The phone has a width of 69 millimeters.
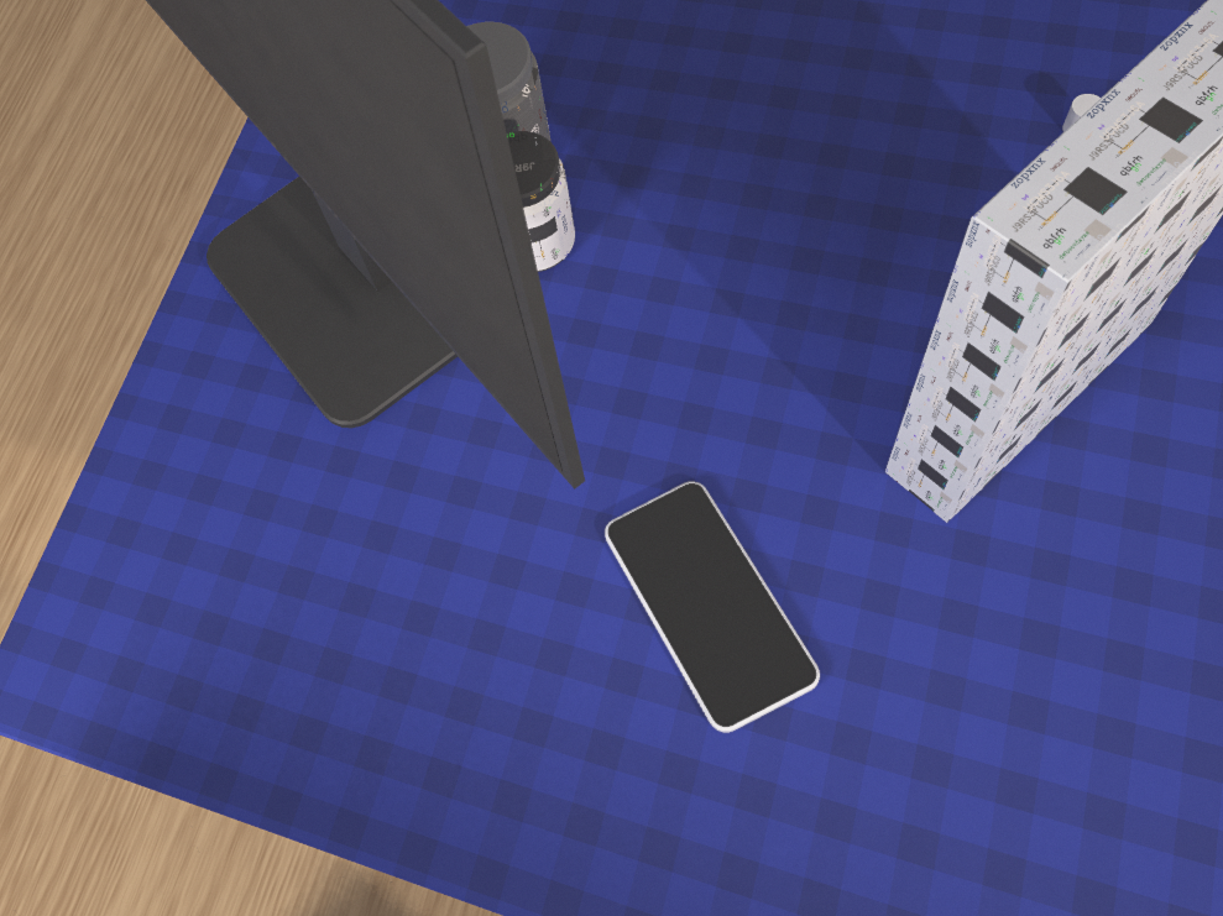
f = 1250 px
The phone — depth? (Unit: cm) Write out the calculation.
True size ≈ 6.9 cm (given)
Edges: (660, 634), (760, 577)
Size in pixels = √((760 - 660)² + (634 - 577)²) = 115 px
Depth = focal length × true size / size in pixels = 1250 × 6.9 / 115 = 75.0 cm
